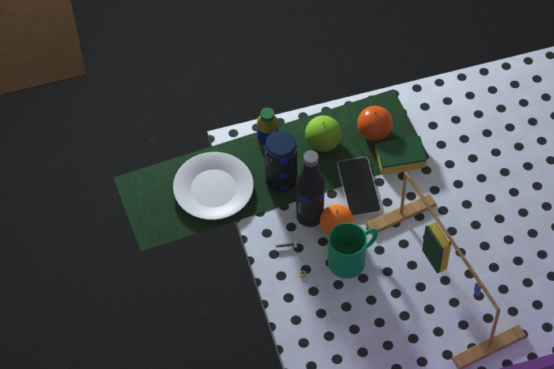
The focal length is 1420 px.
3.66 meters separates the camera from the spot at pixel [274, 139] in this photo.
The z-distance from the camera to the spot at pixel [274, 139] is 3.66 meters.
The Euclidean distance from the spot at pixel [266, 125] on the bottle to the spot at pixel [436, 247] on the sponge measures 0.59 meters.
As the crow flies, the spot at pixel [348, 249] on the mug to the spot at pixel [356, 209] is 0.12 meters.
